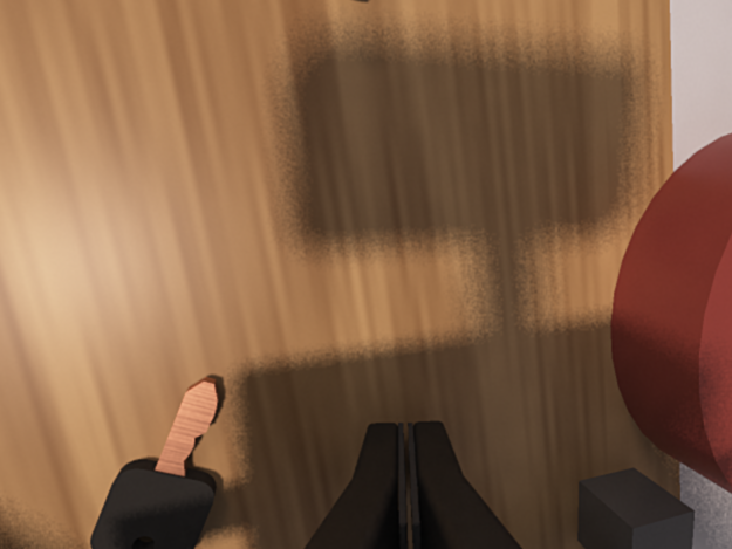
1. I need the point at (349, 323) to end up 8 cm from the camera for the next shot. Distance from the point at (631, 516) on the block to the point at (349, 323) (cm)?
about 8.2 cm
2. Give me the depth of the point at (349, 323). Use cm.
about 9.2 cm
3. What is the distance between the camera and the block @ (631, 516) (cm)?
about 9.7 cm
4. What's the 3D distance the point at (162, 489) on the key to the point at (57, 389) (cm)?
about 2.7 cm
